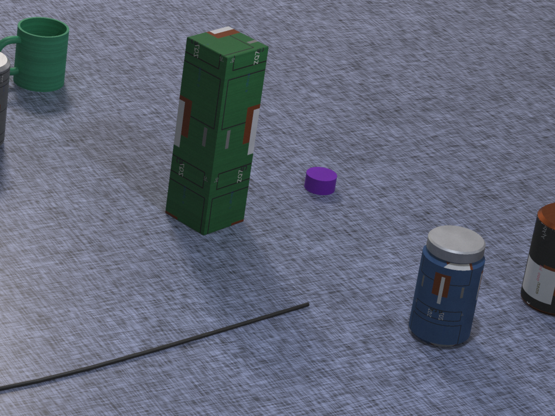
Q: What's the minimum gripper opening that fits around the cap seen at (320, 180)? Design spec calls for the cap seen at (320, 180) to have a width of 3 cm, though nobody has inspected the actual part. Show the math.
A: Depth ≈ 252.6 cm
Edges: (305, 178), (335, 183)
Size in pixels = √((335 − 305)² + (183 − 178)²) = 30 px
Focal length ≈ 2090 px
Actual size = depth × size in pixels ÷ focal length = 252.6 × 30 ÷ 2090 = 3.6 cm
